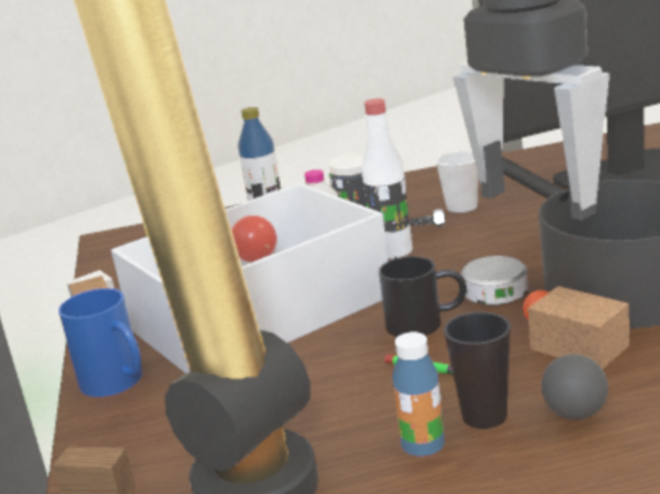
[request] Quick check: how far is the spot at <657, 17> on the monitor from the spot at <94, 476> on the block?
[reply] approximately 1087 millimeters
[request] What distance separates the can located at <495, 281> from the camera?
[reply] approximately 1232 millimeters
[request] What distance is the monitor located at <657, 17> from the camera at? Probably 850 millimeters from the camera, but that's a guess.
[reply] approximately 1495 millimeters
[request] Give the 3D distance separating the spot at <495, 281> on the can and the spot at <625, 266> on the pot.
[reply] approximately 176 millimeters
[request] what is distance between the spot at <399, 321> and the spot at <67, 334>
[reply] approximately 400 millimeters
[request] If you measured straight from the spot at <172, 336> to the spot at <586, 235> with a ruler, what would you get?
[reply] approximately 564 millimeters
